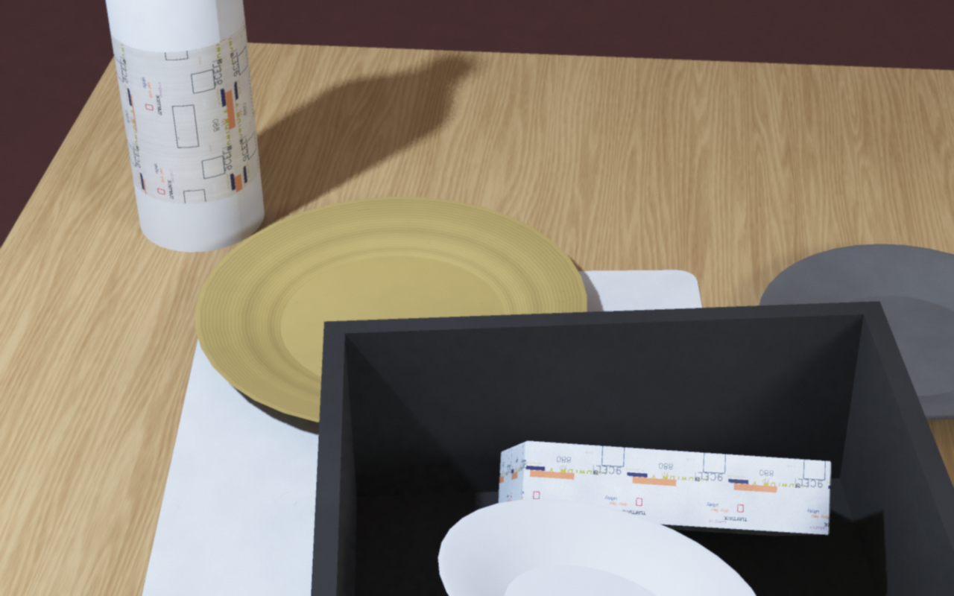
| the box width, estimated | 37 mm |
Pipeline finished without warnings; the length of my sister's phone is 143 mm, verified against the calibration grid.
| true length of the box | 171 mm |
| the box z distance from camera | 859 mm |
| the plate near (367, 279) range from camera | 1158 mm |
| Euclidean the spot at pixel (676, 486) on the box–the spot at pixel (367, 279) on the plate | 362 mm |
